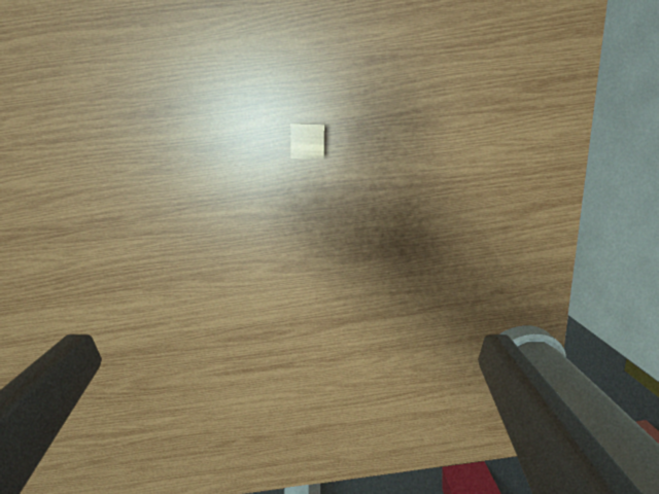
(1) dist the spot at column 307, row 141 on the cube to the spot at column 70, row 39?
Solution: 8.2in
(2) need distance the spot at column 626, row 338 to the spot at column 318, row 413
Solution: 22.7in
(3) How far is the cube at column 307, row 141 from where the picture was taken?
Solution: 11.2in
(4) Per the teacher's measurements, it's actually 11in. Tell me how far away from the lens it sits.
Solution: 11in
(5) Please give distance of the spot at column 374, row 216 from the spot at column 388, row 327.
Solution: 5in
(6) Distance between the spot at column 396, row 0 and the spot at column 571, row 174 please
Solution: 8.9in
